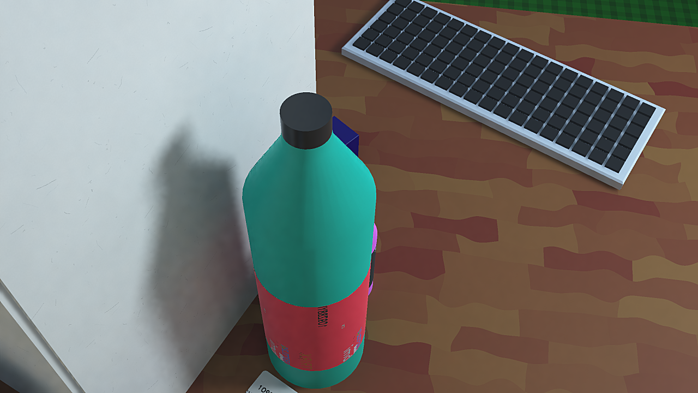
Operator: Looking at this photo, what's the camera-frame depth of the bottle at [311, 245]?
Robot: Around 45.2 centimeters
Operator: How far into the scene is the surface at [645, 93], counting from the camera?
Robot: Around 86 centimeters
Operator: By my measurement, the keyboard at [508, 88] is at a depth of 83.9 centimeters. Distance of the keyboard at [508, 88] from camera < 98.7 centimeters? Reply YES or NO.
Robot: YES
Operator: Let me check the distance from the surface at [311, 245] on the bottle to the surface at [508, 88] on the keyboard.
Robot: Around 46.6 centimeters
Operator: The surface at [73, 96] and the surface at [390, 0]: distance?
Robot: Around 64.2 centimeters
